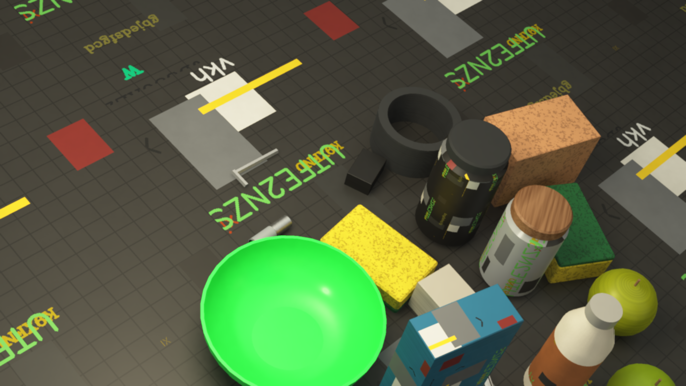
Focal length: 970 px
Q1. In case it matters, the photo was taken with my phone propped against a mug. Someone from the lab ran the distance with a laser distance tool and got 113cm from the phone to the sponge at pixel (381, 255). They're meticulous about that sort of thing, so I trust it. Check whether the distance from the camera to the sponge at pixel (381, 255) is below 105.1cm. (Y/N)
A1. N

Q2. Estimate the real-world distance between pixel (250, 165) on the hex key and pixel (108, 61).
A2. 25cm

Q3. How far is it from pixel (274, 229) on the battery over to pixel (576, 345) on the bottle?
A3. 37.1cm

